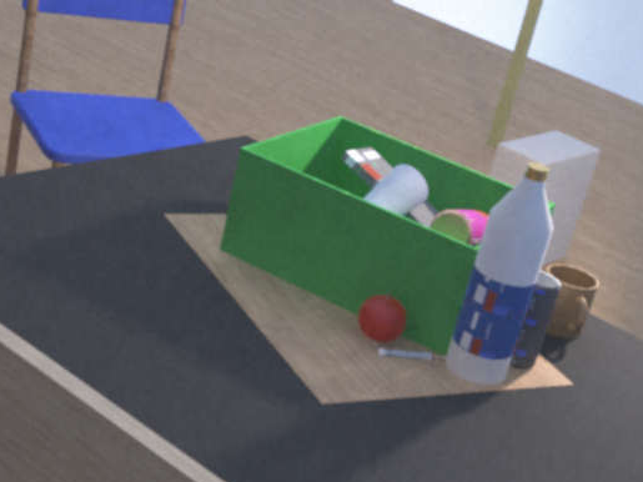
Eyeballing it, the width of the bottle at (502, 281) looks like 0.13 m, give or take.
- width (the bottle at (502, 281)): 0.09 m
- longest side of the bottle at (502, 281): 0.32 m
